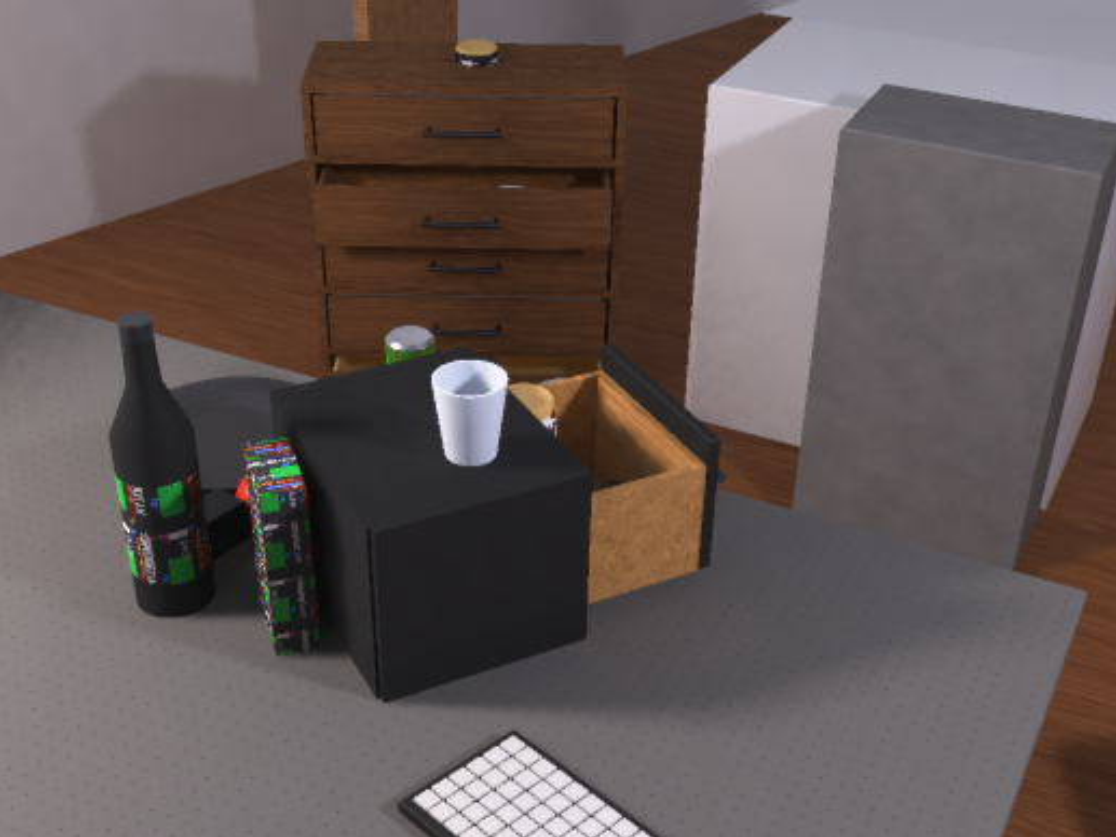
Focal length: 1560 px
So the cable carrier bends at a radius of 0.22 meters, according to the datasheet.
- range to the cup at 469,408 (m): 1.34
